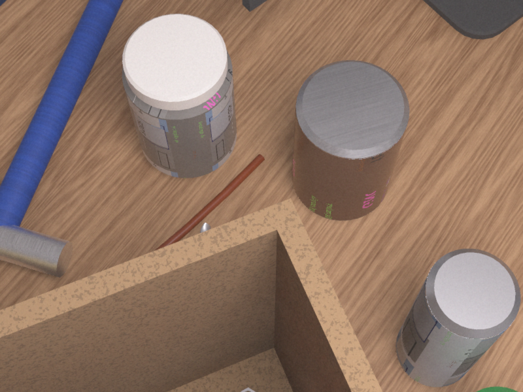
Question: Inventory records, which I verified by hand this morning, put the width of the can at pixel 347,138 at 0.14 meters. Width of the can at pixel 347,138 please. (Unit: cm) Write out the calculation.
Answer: Physical size ≈ 14.0 cm (your figure)
Answer: 14.0 cm
